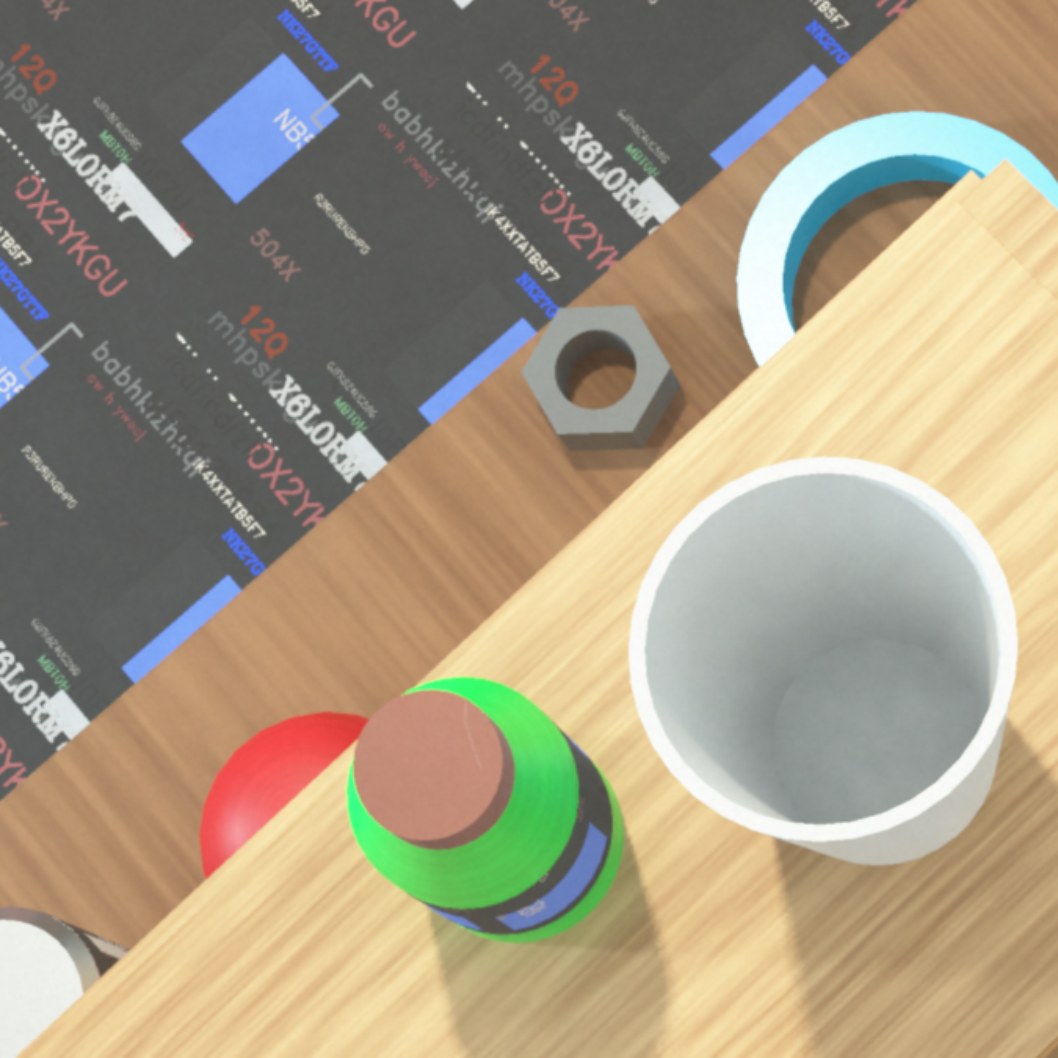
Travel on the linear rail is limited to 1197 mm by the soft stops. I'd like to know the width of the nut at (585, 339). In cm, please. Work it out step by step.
Distance ≈ 111.3 cm
Edge pixels: (545, 411), (656, 345)
Size in the image = √((656 − 545)² + (411 − 345)²) = 129 px
Focal length ≈ 3790 px
True size = distance × size in the image ÷ focal length = 111.3 × 129 ÷ 3790 = 3.8 cm
